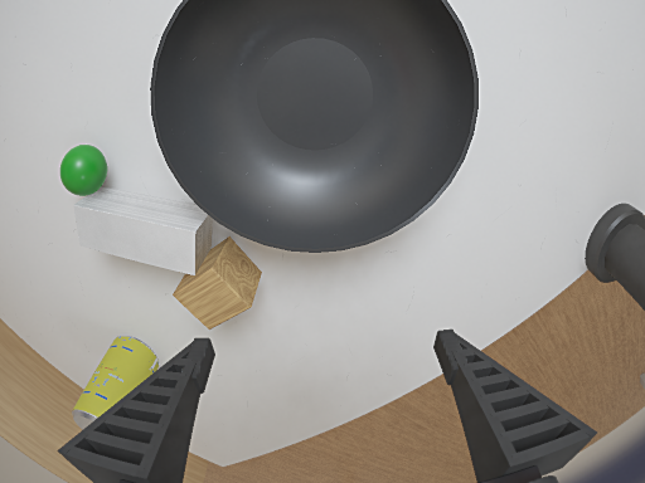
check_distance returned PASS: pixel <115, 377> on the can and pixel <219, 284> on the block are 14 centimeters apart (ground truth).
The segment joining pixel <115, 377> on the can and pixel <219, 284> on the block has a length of 14 centimeters.
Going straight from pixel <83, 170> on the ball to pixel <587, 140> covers 30.5 centimeters.
